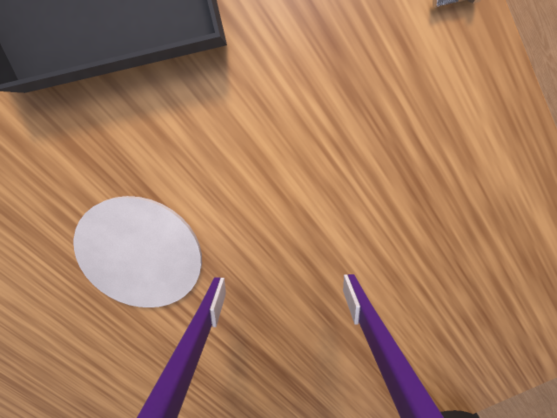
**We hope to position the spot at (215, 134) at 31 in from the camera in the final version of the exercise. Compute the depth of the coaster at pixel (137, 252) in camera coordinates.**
around 8.7 in

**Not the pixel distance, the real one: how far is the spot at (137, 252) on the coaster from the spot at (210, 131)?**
around 4.6 in

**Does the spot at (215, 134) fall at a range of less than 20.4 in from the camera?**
yes

